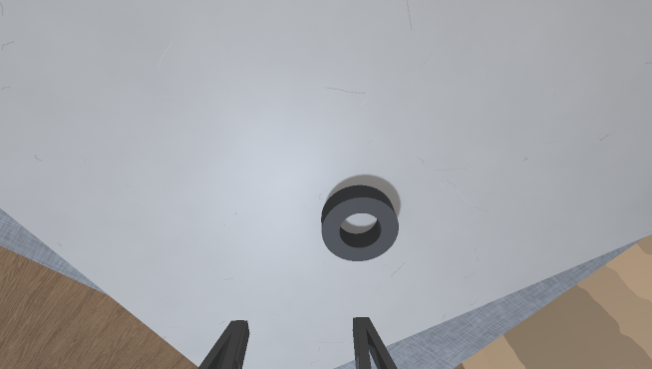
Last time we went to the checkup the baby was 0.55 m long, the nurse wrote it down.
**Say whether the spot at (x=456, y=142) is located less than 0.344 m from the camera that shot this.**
yes

